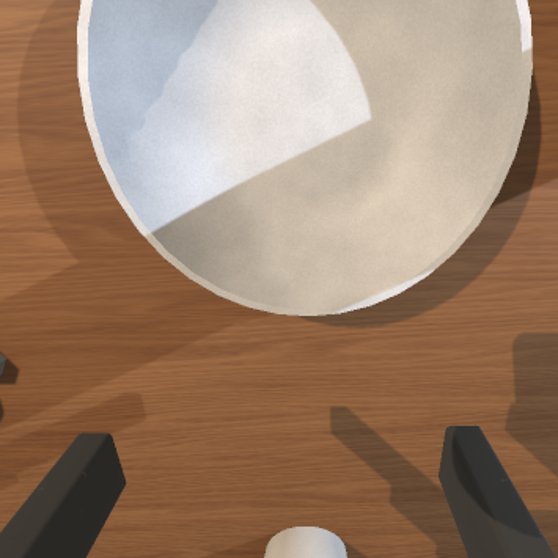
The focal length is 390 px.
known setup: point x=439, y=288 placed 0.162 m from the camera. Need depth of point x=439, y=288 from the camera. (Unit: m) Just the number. 0.162
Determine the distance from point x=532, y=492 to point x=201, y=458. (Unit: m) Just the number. 0.188
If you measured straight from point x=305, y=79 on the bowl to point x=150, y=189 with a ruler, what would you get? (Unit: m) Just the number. 0.064
